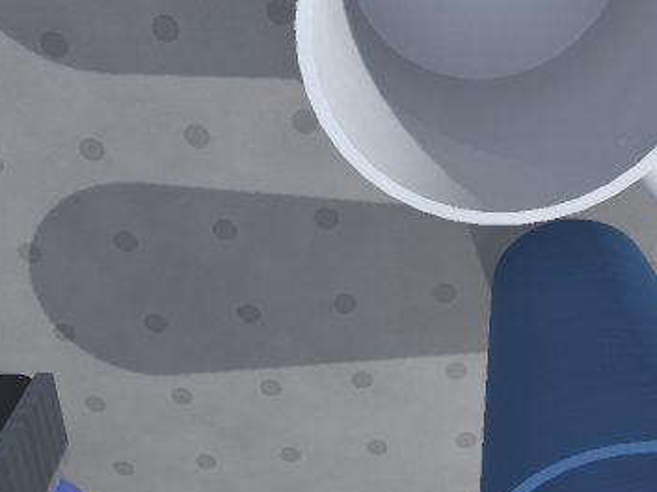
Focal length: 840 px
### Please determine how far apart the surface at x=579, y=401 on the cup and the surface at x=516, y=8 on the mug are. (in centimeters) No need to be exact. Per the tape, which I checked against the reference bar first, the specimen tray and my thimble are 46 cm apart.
11

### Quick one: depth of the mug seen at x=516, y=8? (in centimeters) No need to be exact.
22

